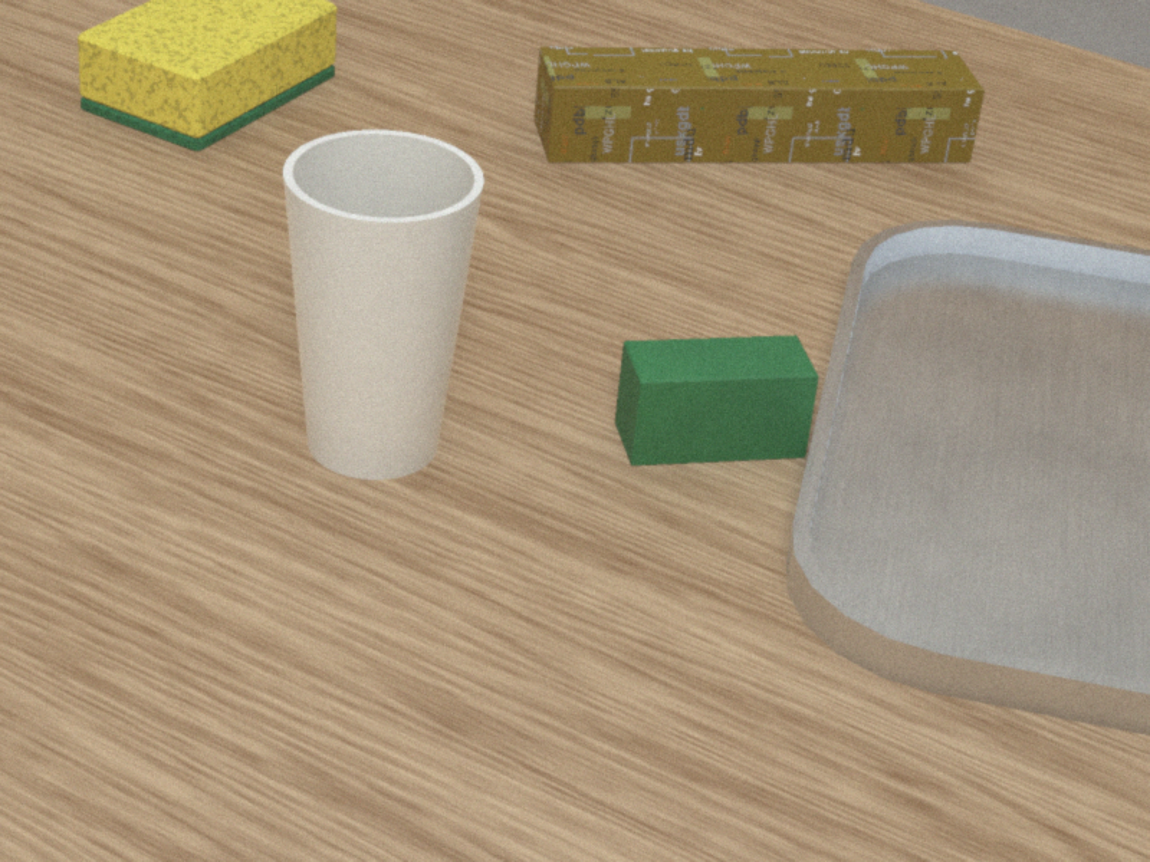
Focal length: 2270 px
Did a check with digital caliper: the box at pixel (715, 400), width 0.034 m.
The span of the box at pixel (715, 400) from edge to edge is 0.034 m.
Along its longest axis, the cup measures 0.091 m.
